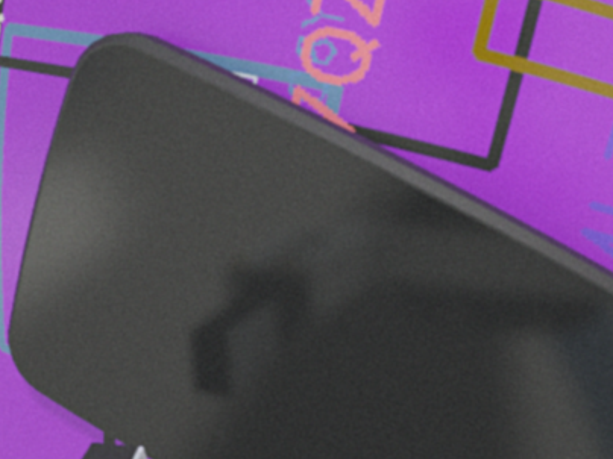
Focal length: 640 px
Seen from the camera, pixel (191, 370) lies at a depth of 11 centimetres.
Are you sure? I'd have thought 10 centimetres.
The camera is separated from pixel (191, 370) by 11 centimetres.
